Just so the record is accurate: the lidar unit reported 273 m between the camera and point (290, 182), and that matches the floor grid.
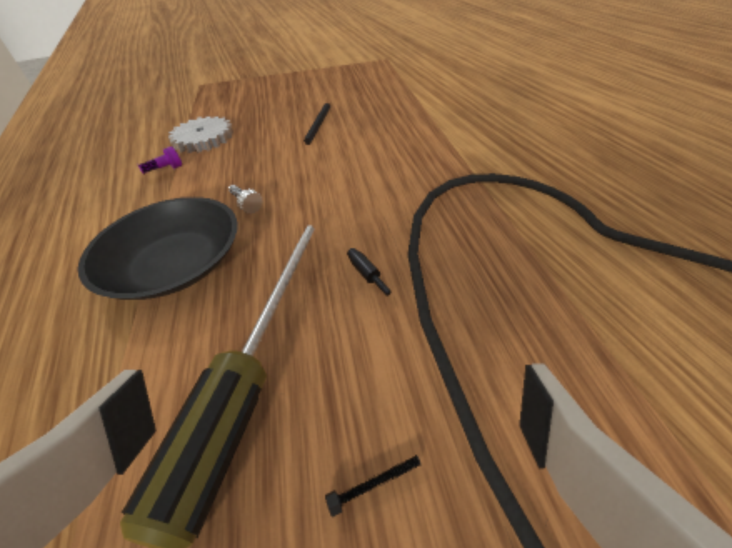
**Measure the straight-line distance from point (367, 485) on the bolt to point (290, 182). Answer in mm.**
200 millimeters

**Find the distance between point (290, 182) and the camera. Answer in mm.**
273 m can't be right. It looks like about 273 millimeters.

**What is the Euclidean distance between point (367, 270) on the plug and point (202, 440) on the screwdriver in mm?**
101 millimeters

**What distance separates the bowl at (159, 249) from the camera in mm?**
229 millimeters

